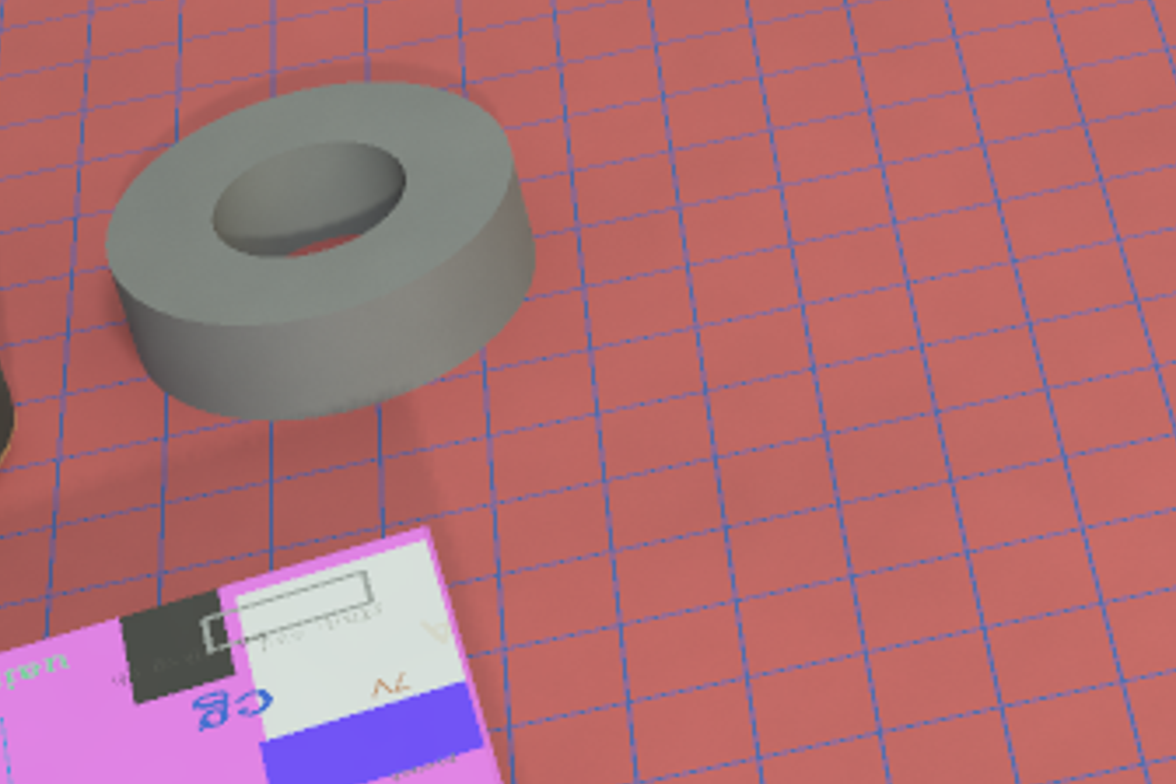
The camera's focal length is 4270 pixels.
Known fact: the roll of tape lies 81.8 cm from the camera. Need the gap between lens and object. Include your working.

Distance = 81.8 cm (given)
There's nothing to calculate: the depth is 81.8 cm.
